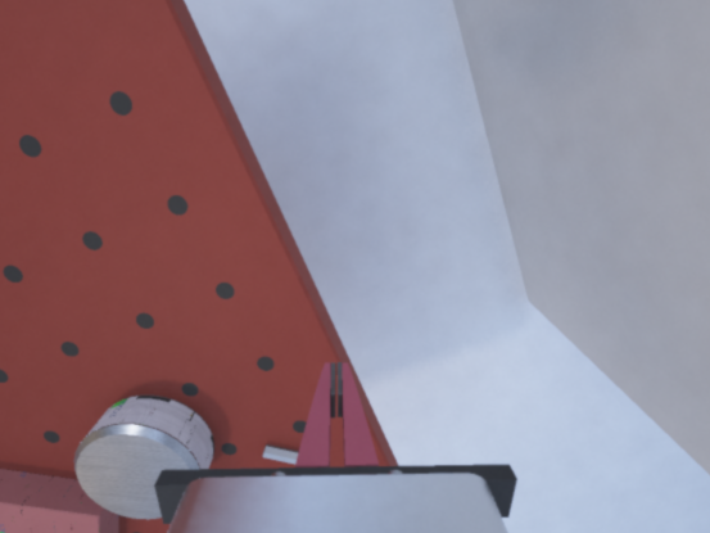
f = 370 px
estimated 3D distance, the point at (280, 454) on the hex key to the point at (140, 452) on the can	94 millimetres.
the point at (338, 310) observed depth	1011 millimetres.
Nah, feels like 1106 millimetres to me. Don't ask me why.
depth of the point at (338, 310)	1011 millimetres.
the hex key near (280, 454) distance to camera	276 millimetres.
